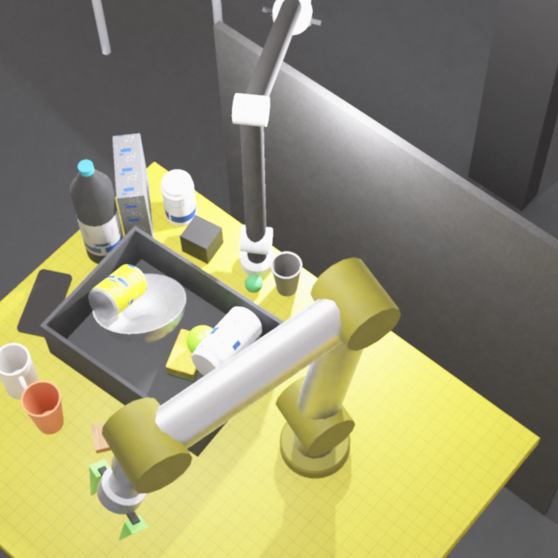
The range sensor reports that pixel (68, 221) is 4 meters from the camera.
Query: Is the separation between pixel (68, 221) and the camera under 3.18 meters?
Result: No
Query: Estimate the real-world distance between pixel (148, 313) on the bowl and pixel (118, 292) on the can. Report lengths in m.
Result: 0.13 meters
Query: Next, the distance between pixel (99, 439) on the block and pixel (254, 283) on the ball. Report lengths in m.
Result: 0.46 meters
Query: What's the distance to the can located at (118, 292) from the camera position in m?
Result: 2.65 meters
